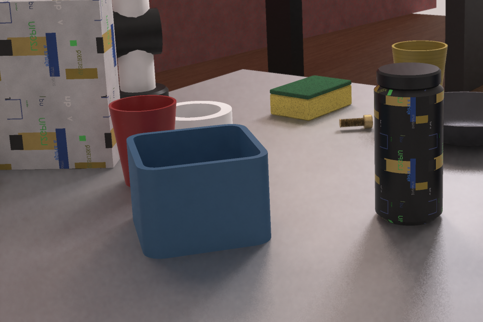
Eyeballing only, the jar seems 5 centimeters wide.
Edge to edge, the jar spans 7 centimeters.
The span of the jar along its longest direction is 16 centimeters.
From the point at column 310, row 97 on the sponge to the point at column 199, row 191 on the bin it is 46 centimeters.
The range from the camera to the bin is 81 centimeters.
